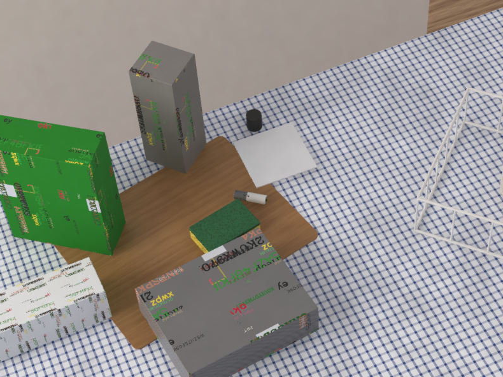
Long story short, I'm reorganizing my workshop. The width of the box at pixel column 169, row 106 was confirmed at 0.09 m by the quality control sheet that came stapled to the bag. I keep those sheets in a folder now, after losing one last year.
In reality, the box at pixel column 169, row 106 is 0.09 m wide.
